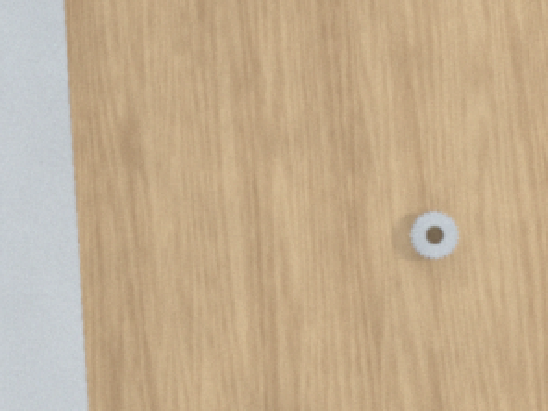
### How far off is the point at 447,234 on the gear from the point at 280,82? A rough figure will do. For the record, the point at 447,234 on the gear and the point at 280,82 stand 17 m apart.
Roughly 0.14 m. The 17 m figure must have the wrong number or unit.

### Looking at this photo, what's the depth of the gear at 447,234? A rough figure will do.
0.33 m or so.

